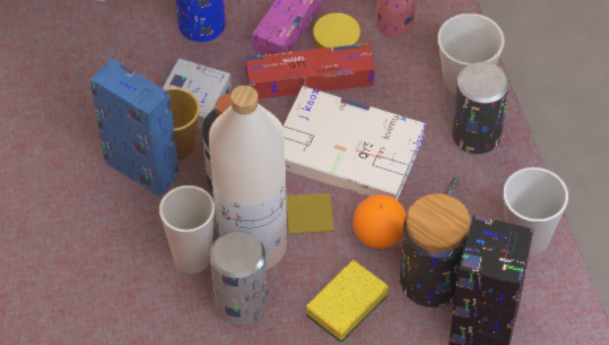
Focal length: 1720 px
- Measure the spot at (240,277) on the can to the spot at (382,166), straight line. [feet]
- The distance is about 1ft.
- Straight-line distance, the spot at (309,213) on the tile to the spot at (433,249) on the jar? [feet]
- They're about 0.8ft apart.
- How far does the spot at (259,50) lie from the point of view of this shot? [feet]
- Estimated at 7.7ft.
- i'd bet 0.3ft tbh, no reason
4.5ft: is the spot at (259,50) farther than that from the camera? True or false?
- true
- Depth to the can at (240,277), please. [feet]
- It's about 6.7ft away.
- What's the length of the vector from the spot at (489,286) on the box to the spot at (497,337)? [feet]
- roughly 0.4ft
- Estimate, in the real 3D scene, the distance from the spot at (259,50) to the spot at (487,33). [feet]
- That's roughly 1ft.
